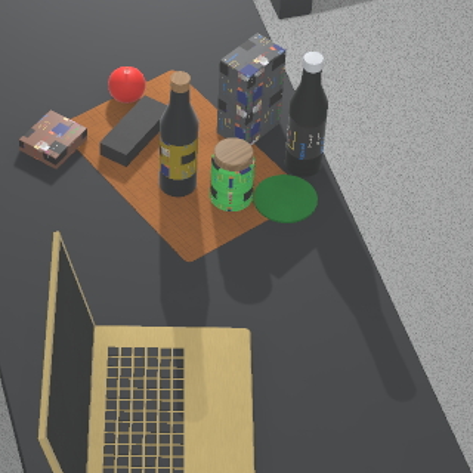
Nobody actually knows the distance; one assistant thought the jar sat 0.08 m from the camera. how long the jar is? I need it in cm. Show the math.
Depth ~ 267.8 cm
Edges: (232, 138), (232, 210)
Apparent size = 210 - 138 = 72 px
Focal length ~ 1720 px
Real size = depth * apparent size / focal length = 267.8 * 72 / 1720 = 11.2 cm
